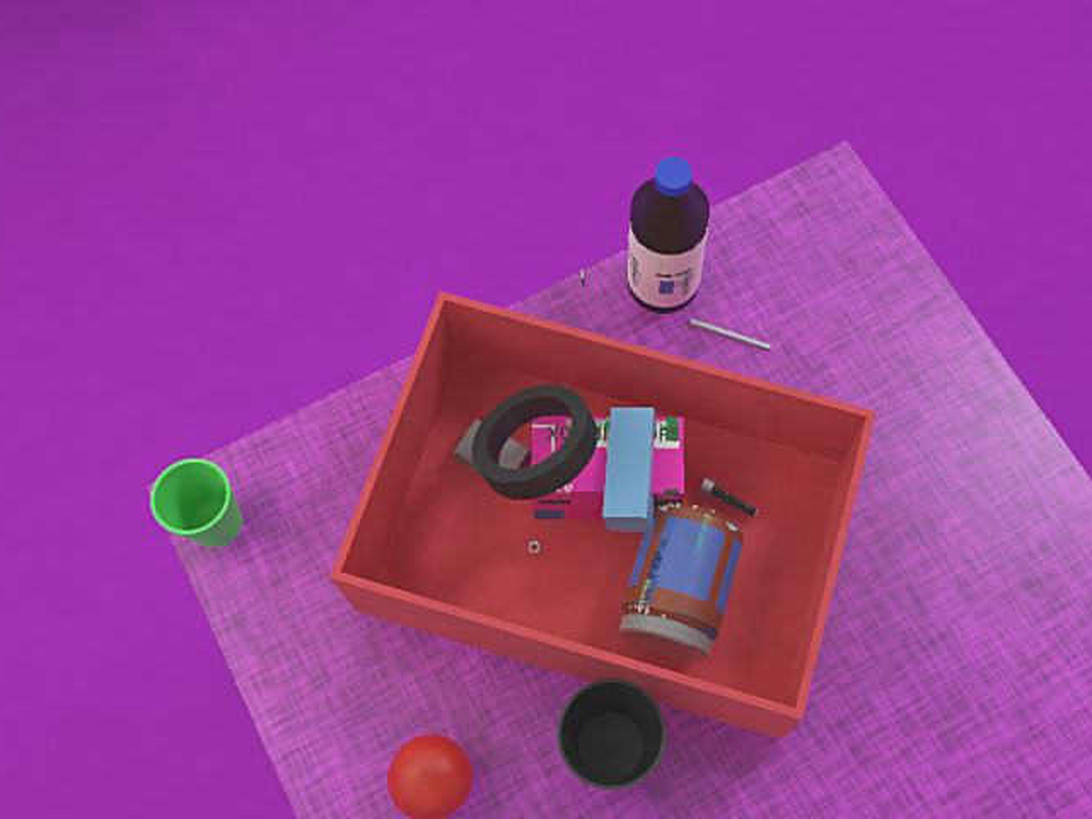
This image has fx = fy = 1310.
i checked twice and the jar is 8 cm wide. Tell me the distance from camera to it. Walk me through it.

True size ≈ 8.0 cm (your figure)
Edges: (633, 566), (728, 595)
Apparent size = sqrt((728 - 633)^2 + (595 - 566)^2) = 99 px
Distance = focal length * true size / apparent size = 1310 * 8.0 / 99 = 105.9 cm
